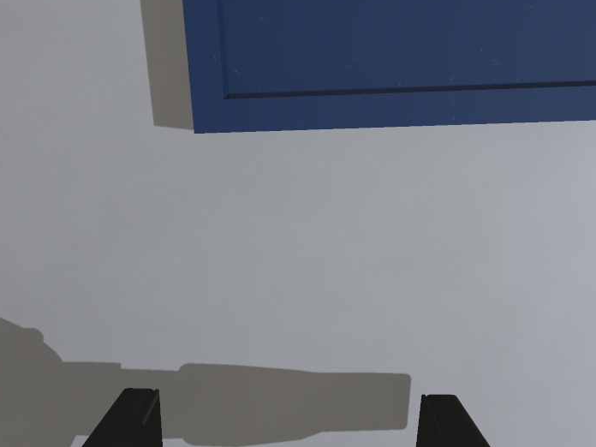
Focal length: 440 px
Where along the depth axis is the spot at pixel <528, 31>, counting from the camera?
About 101mm.
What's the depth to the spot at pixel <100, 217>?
About 118mm.
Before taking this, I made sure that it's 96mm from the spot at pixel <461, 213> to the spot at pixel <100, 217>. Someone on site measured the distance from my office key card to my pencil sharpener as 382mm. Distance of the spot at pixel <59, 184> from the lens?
About 117mm.
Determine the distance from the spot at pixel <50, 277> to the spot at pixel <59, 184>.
About 27mm.
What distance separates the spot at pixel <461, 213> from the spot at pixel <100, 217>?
96mm.
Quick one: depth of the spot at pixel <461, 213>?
About 115mm.
